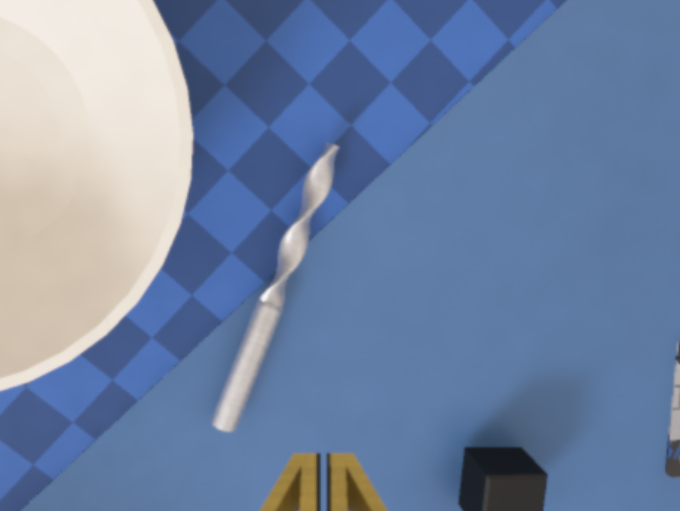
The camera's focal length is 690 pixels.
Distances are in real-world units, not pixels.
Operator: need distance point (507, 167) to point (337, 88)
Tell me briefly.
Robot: 6.2 cm or so.
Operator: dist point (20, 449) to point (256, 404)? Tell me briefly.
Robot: roughly 7.5 cm
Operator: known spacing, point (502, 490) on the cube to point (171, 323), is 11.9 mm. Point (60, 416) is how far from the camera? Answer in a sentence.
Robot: Point (60, 416) sits about 21.7 cm away.
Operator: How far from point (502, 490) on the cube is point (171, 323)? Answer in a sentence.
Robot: About 11.9 cm, going by the photo. Is 11.9 mm a typo?
